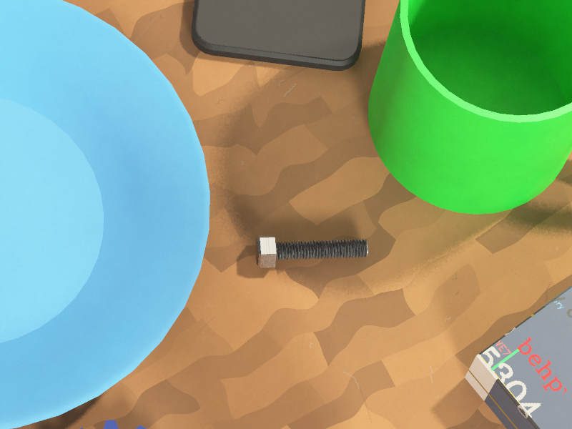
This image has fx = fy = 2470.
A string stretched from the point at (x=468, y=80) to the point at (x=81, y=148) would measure 16.9 centimeters.
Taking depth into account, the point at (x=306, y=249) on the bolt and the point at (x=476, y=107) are 10.5 centimeters apart.
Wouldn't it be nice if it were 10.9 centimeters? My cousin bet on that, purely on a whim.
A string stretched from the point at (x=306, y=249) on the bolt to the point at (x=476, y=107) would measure 10.5 centimeters.
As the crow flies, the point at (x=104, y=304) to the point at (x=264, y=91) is 12.2 centimeters.
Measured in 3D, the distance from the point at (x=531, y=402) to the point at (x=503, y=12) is 17.6 centimeters.
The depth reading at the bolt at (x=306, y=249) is 101.7 centimeters.
